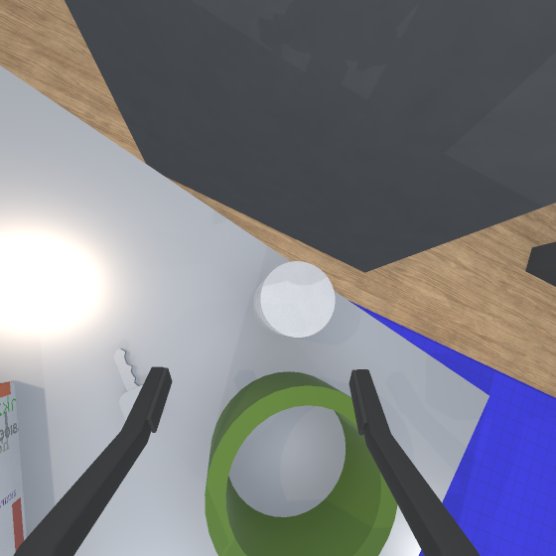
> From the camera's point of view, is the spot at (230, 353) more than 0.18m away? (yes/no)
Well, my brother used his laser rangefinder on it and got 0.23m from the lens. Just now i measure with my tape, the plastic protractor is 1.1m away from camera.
Yes
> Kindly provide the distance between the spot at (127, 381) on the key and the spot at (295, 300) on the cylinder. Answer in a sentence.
The distance from the spot at (127, 381) on the key to the spot at (295, 300) on the cylinder is 0.126m.
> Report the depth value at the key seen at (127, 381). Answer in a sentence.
The key seen at (127, 381) has a depth from the camera of 0.213m.
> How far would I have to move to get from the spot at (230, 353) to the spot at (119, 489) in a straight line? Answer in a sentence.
The direct distance between the spot at (230, 353) and the spot at (119, 489) works out to 0.11m.
